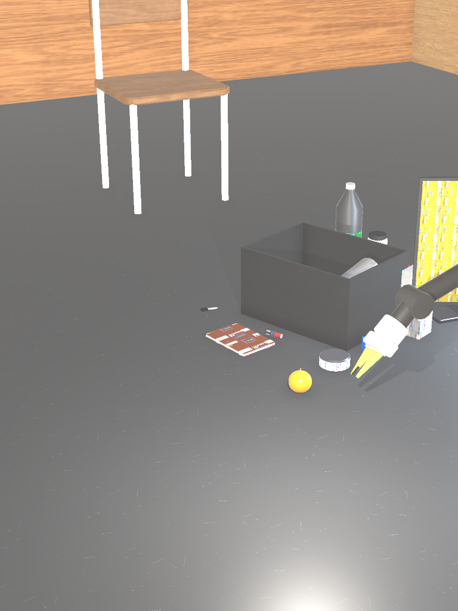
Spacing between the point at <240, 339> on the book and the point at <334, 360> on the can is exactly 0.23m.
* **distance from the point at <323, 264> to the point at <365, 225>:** 0.5m
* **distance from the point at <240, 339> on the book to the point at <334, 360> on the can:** 0.23m
